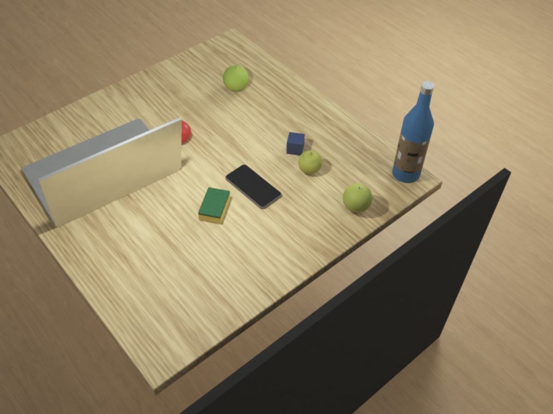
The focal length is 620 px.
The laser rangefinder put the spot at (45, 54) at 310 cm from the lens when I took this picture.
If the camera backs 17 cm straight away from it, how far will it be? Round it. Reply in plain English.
It works out to 327 cm.

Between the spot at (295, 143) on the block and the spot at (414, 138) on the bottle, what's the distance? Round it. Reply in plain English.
33 cm

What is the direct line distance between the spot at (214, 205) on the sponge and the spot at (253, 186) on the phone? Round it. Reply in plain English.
13 cm

